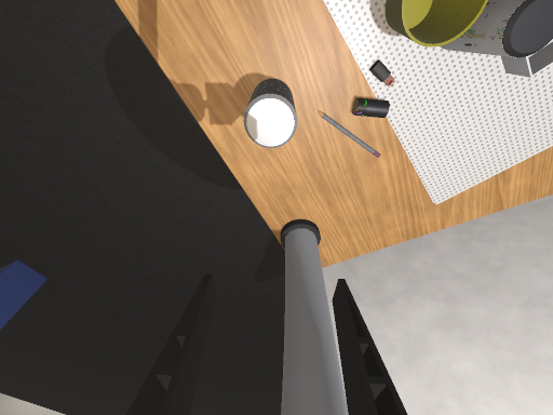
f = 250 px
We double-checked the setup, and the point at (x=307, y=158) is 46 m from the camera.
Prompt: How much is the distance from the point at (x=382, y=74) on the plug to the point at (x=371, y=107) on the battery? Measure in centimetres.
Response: Straight line: 4.7 centimeters.

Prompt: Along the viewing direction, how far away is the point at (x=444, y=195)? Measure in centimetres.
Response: Roughly 50.2 centimeters from the viewpoint.

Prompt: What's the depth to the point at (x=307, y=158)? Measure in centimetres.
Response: 46 m can't be right. It looks like about 45.8 centimeters.

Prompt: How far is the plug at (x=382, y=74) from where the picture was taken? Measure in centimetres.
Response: Around 36.5 centimeters.

